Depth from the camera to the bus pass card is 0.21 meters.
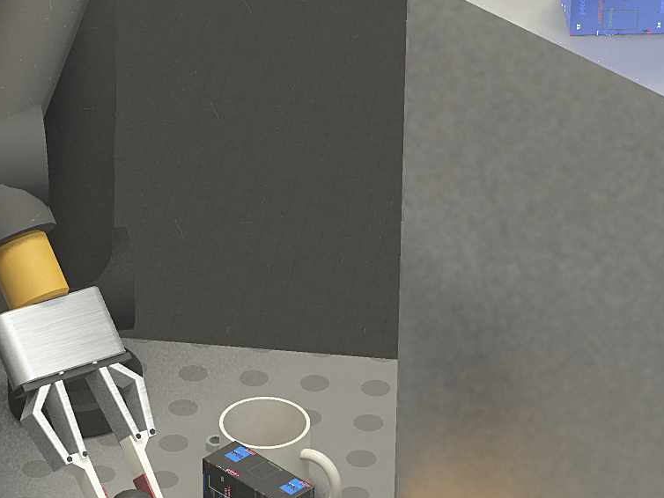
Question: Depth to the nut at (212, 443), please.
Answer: 3.15 meters

